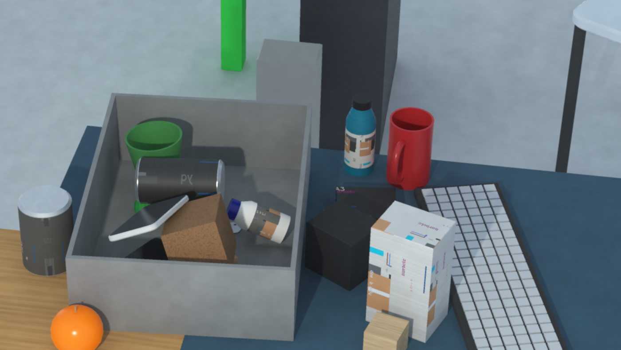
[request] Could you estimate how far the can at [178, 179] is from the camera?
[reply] 2.4 metres.
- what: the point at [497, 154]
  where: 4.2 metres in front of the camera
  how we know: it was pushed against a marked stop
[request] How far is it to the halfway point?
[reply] 2.1 metres.
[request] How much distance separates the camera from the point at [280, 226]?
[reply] 2.43 metres.
